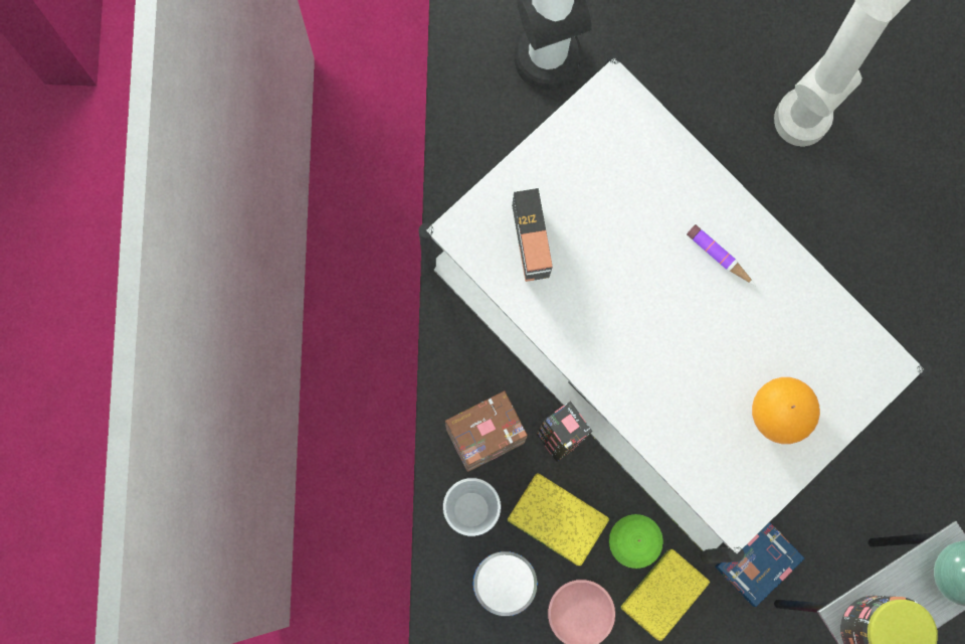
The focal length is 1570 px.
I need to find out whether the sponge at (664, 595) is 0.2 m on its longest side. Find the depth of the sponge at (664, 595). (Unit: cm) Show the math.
Real size ≈ 9.4 cm
Endpoints: (640, 624), (689, 565)
Size in the image = √((689 - 640)² + (624 - 565)²) = 77 px
Depth = focal length · real size / size in the image = 1570 · 9.4 / 77 = 191.7 cm
